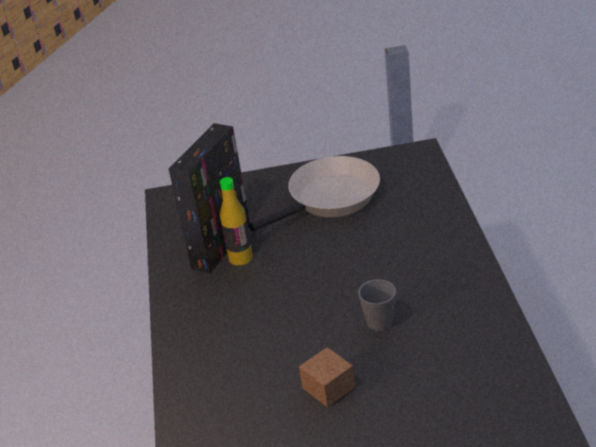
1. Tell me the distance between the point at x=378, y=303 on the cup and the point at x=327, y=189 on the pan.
It comes to 1.9 ft.
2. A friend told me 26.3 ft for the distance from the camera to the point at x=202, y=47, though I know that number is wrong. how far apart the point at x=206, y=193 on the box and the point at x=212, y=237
Around 0.4 ft, point to point.
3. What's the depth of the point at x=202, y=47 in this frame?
16.3 ft from the camera.
